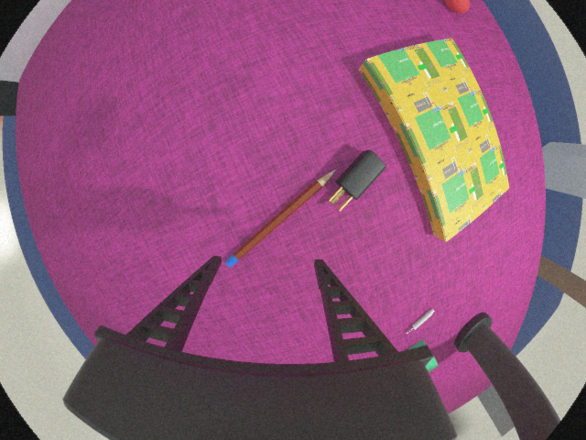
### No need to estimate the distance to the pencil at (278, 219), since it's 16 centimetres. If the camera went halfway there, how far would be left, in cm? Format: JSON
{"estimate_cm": 8}

